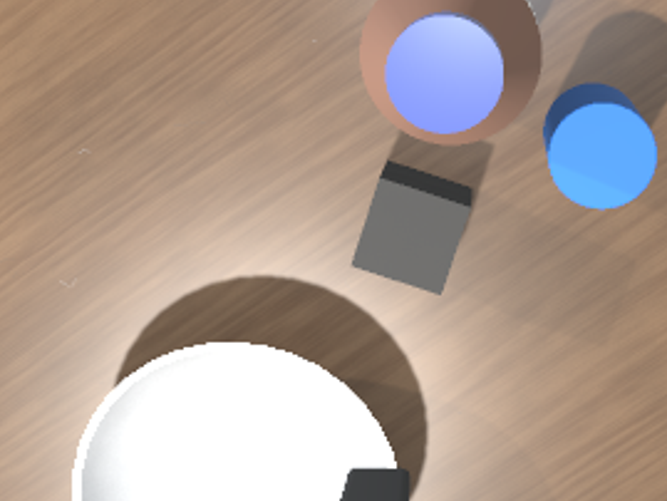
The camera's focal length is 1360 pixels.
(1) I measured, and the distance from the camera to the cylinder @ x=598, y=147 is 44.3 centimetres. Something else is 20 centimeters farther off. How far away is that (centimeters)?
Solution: 64.3 centimeters
